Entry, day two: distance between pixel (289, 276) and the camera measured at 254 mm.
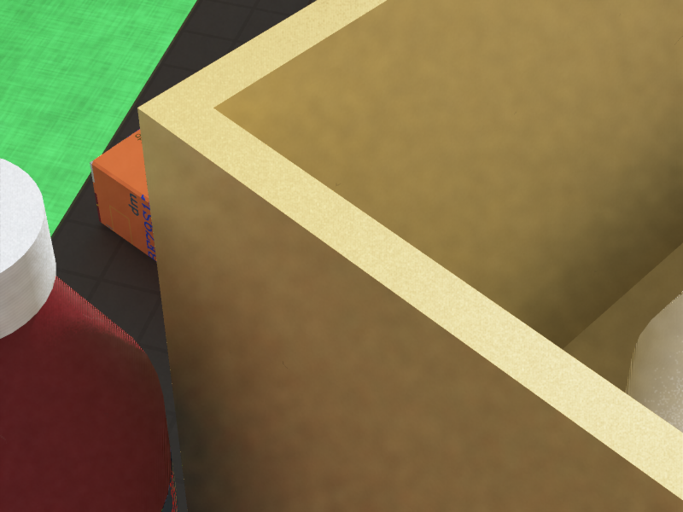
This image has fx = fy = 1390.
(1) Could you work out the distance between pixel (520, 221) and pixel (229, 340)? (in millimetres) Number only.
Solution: 134
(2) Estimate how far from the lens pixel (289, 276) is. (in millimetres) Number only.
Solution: 254
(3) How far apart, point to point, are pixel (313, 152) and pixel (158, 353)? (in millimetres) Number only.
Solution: 201
